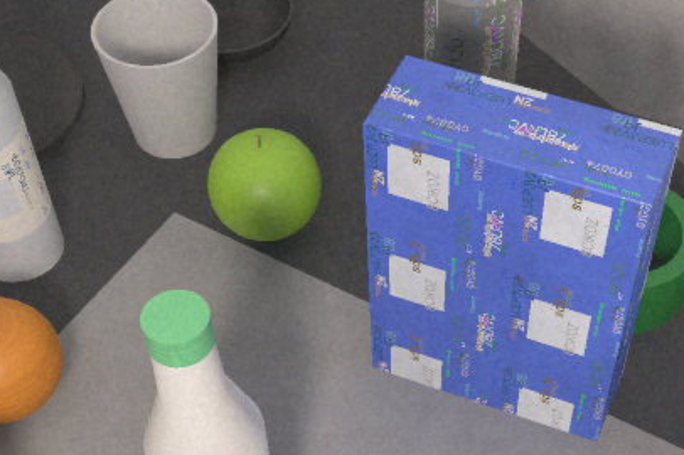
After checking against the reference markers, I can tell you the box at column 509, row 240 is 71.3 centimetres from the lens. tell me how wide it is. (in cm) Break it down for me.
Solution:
Depth: about 71.3 cm (as stated)
Edges: (365, 211), (642, 286)
Size in pixels = sqrt((642 - 365)^2 + (286 - 211)^2) = 287 px
Focal length: about 1230 px
Actual size = depth * size in pixels / focal length = 71.3 * 287 / 1230 = 16.6 cm
